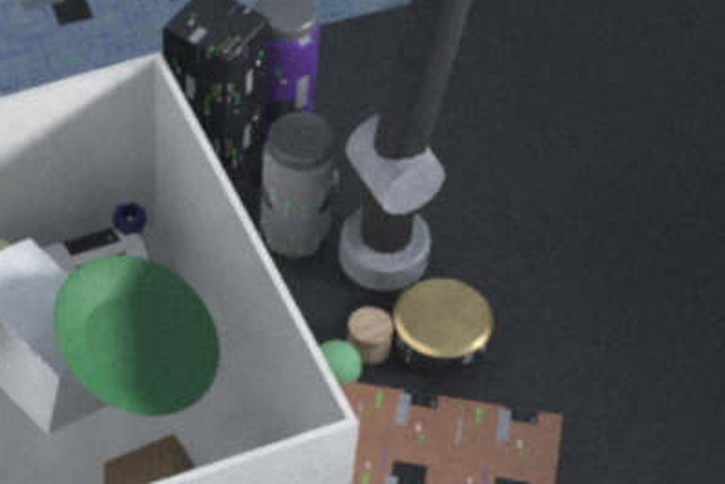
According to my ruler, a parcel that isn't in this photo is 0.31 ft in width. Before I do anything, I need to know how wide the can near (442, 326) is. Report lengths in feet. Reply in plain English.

I'd put it at 0.3 ft.

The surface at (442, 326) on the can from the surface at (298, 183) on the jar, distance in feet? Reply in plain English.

The distance is about 0.6 ft.

